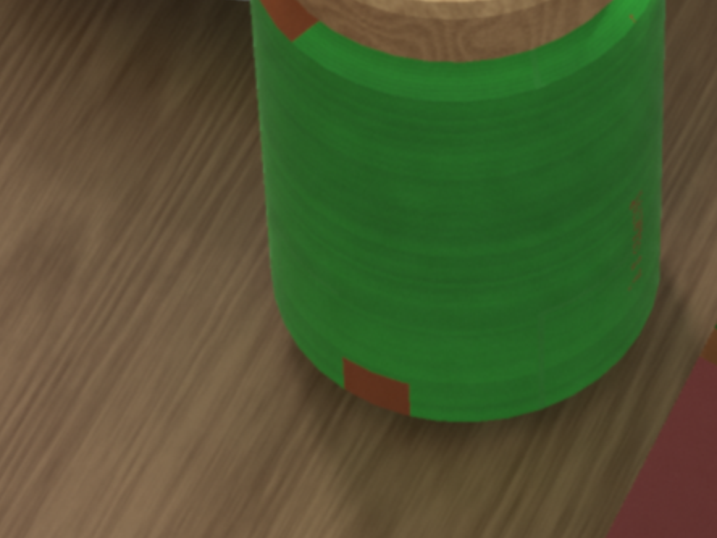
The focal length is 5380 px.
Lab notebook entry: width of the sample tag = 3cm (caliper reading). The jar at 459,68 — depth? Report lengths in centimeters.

87.7cm

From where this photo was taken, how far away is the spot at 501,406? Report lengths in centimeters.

94.9cm

